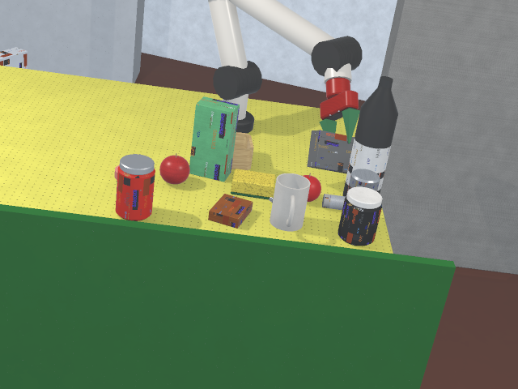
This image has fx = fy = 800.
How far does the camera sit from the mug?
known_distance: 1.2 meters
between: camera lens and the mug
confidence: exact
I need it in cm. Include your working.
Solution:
Depth = 120.0 cm (from the question)
There's nothing to calculate: the depth is 120.0 cm.
